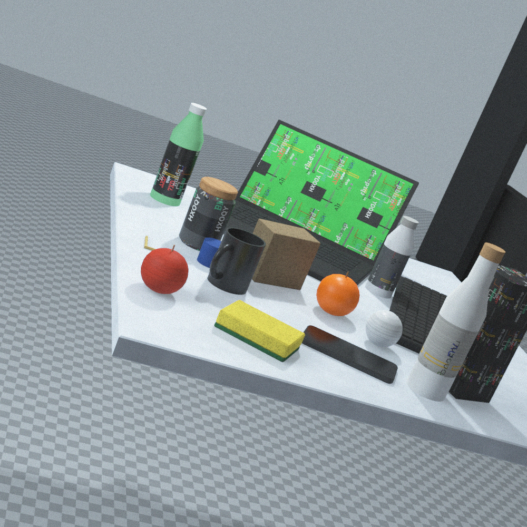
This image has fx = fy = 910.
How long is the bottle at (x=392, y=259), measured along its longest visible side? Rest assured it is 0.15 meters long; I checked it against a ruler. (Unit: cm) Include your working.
Physical size ≈ 15.0 cm (given)
Answer: 15.0 cm
